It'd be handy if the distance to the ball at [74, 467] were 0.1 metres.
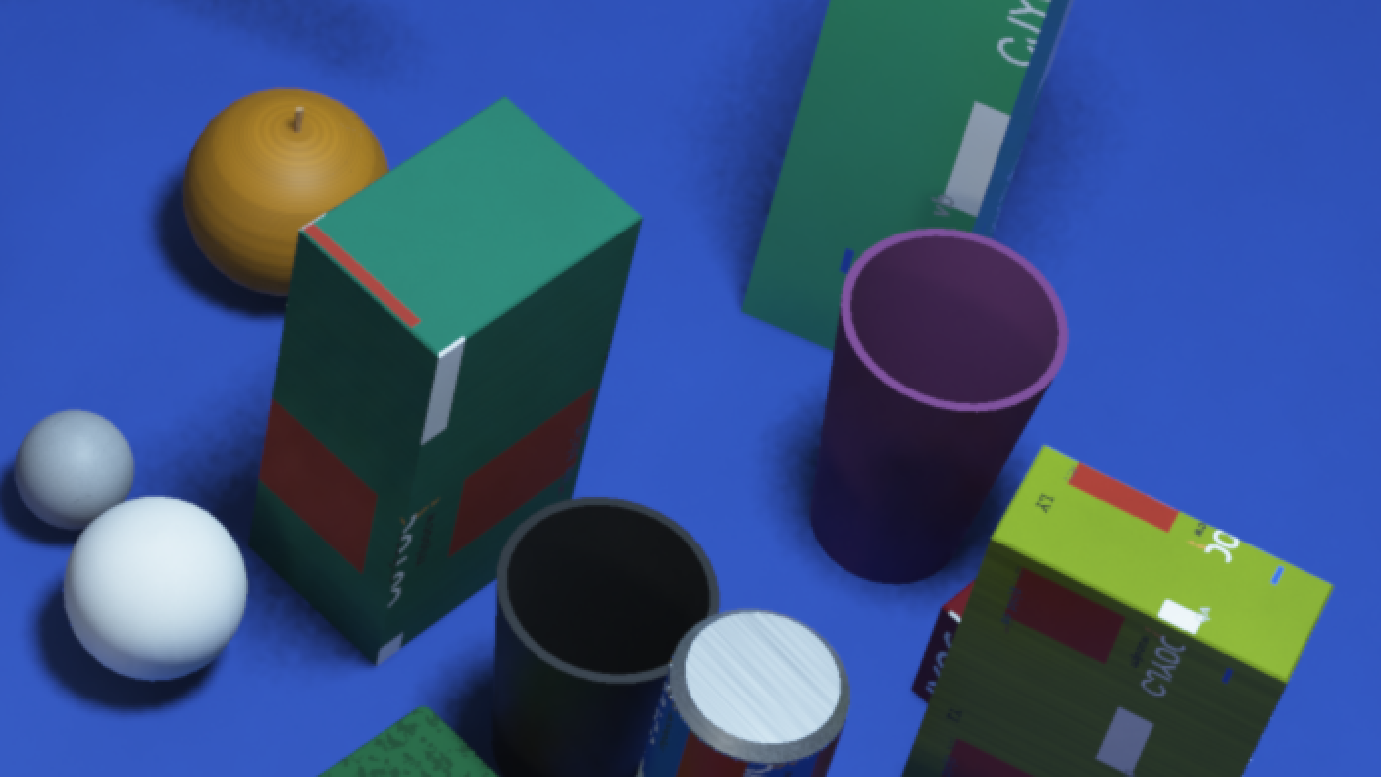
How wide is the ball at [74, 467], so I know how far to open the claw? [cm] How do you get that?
Distance ≈ 145.8 cm
Endpoints: (24, 501), (122, 434)
Apparent span = √((122 - 24)² + (501 - 434)²) = 119 px
Focal length ≈ 4630 px
True span = distance × apparent span / focal length = 145.8 × 119 / 4630 = 3.7 cm
